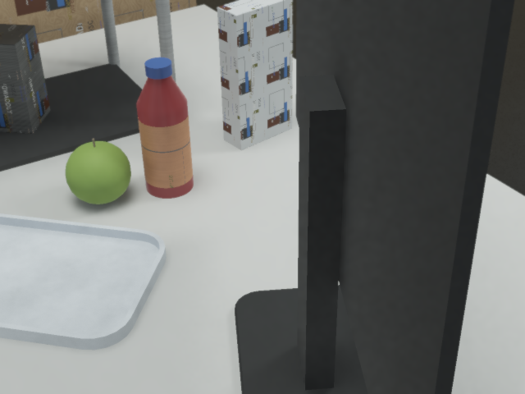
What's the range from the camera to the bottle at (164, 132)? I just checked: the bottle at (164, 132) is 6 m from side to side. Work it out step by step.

6 m can't be right, so I'll go by the picture.
Physical size ~ 5.6 cm
Edge pixels: (140, 130), (189, 125)
Apparent size = sqrt((189 - 140)**2 + (130 - 125)**2) = 49 px
Focal length ~ 810 px
Distance from the camera = focal length * physical size / apparent size = 810 * 5.6 / 49 = 92.6 cm
